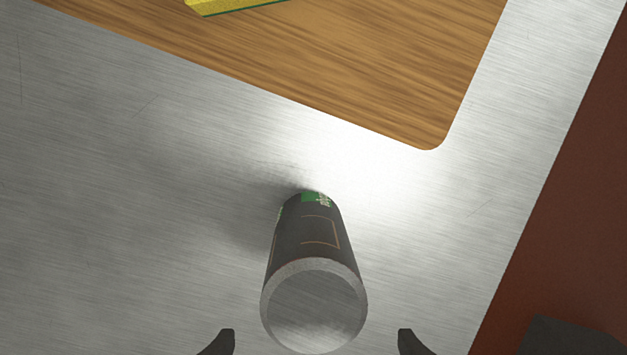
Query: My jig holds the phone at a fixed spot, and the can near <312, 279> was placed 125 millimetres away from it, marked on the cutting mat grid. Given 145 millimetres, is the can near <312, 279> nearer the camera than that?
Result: Yep
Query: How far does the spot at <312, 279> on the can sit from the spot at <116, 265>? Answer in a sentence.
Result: The spot at <312, 279> on the can and the spot at <116, 265> are 157 millimetres apart.
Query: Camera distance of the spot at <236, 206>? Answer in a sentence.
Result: The camera is separated from the spot at <236, 206> by 219 millimetres.
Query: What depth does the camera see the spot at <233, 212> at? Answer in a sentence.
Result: The camera is separated from the spot at <233, 212> by 220 millimetres.
